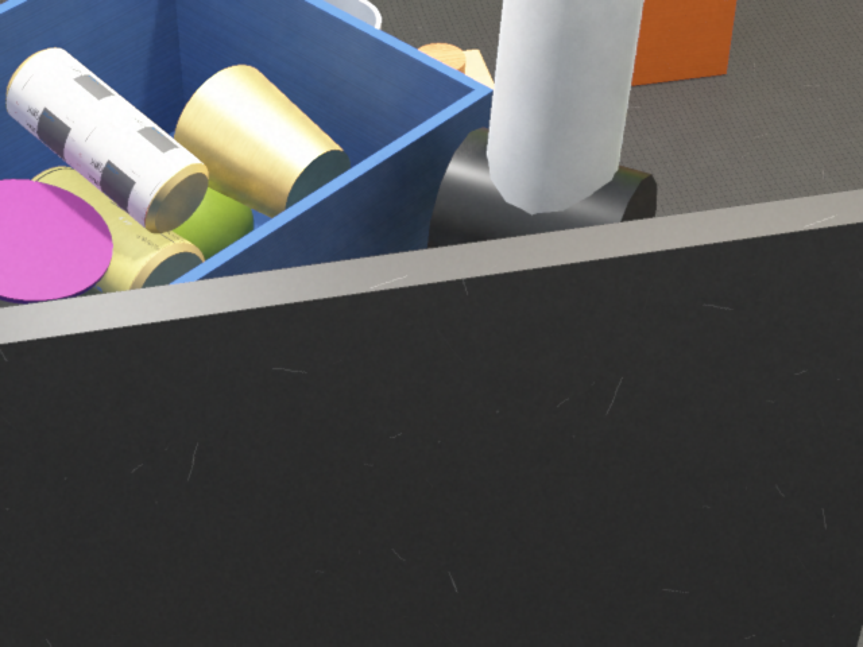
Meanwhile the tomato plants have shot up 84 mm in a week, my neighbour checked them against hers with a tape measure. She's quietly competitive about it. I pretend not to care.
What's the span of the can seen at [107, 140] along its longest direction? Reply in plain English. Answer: close to 139 mm
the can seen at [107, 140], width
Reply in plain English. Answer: I'd estimate 51 mm.
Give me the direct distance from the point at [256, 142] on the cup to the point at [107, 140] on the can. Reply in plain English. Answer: About 96 mm, straight-line.
